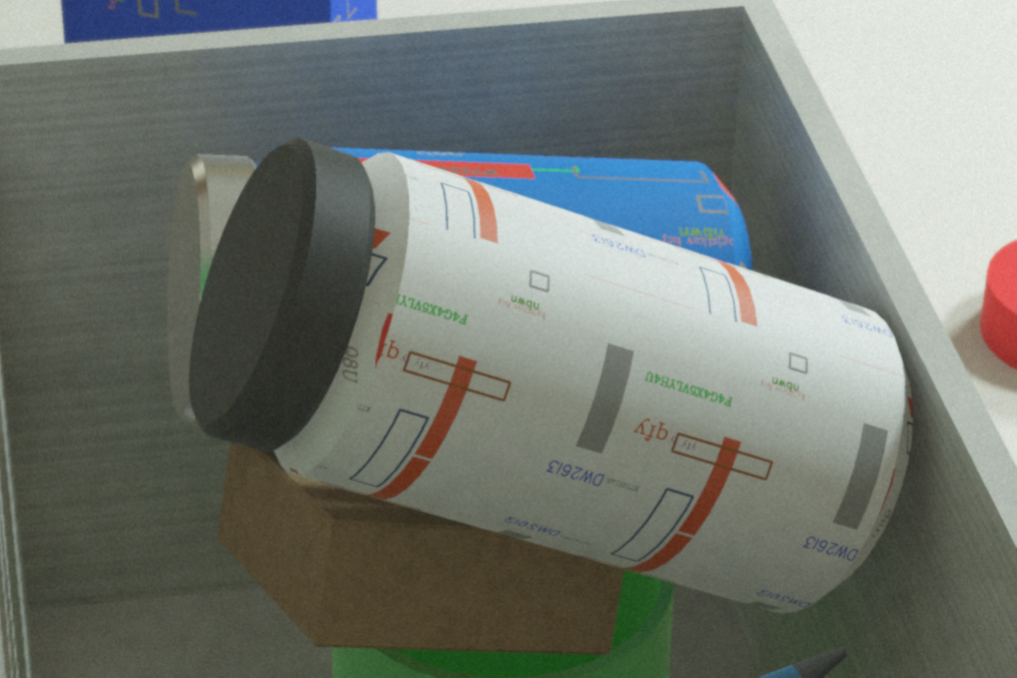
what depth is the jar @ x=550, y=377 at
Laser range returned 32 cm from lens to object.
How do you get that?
Distance = 32.0 cm (given)
Answer: 32.0 cm
